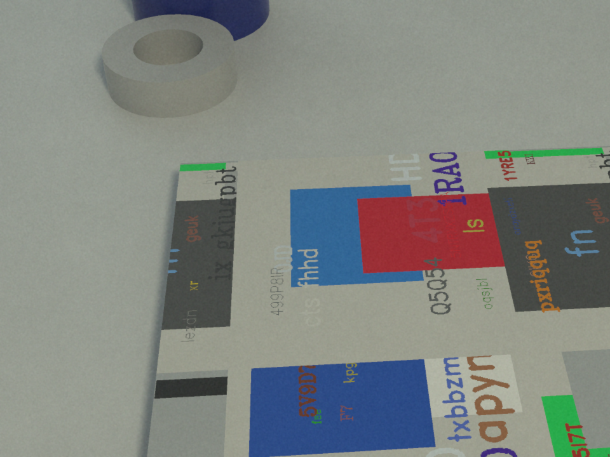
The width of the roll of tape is 0.059 meters.
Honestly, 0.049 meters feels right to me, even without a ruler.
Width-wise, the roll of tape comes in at 0.059 meters.
